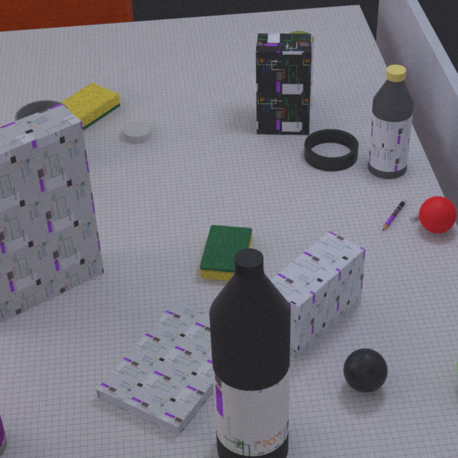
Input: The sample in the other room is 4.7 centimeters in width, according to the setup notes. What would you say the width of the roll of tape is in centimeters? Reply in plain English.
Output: That'd be about 8.9 centimeters.
